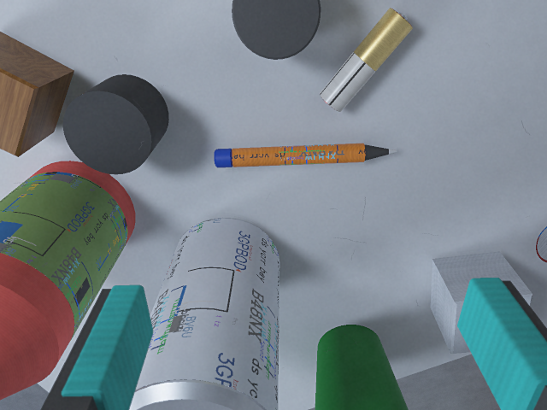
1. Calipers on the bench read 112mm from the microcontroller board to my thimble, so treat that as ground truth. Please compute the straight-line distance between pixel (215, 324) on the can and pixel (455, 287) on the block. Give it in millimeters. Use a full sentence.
The straight-line distance between pixel (215, 324) on the can and pixel (455, 287) on the block is 144mm.
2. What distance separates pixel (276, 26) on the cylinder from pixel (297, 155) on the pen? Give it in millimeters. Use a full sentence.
Taking depth into account, pixel (276, 26) on the cylinder and pixel (297, 155) on the pen are 71mm apart.
